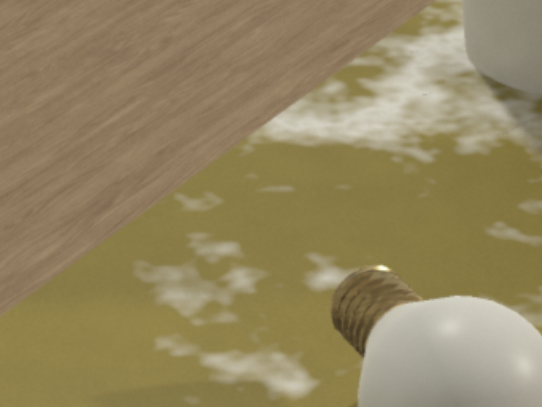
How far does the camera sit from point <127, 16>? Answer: 107.3 inches
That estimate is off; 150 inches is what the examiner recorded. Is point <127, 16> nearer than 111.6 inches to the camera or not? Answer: nope
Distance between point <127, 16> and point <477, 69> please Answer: 120.3 inches
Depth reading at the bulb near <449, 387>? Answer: 20.4 inches
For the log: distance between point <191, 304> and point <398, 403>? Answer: 5 inches
